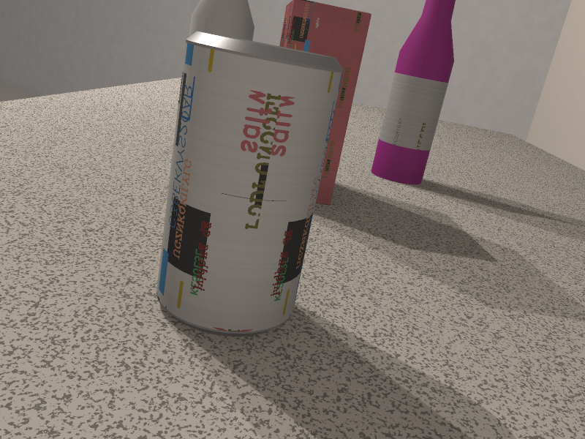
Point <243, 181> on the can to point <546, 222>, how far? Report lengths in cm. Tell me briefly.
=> It comes to 44.5 centimeters.
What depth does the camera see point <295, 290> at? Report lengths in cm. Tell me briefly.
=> Roughly 24.4 centimeters from the viewpoint.
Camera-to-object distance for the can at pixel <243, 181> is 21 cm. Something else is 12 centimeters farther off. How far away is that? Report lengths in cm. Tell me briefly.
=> That would be 33 centimeters.
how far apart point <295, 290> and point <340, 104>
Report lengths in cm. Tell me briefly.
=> I get 23.2 centimeters.
